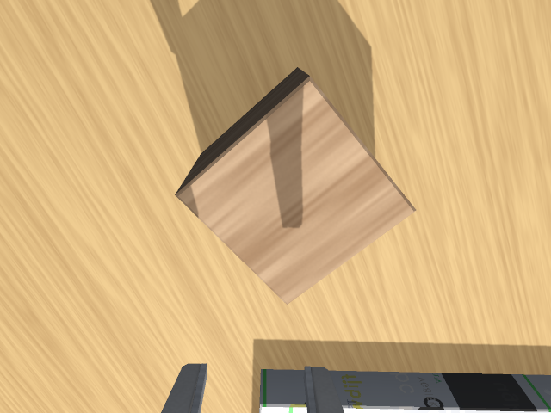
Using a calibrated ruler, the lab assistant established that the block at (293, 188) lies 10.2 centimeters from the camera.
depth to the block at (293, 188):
10.2 centimeters
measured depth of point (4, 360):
17.5 centimeters
